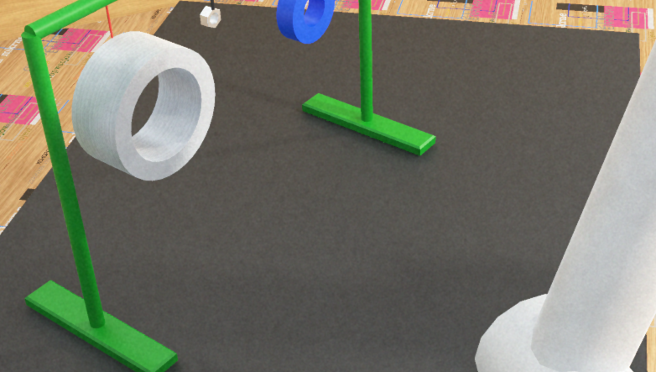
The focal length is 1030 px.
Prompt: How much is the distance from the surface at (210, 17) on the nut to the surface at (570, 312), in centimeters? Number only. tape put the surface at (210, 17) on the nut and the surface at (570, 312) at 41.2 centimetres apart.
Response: 41.2

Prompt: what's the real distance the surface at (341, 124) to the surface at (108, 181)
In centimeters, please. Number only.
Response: 26.1

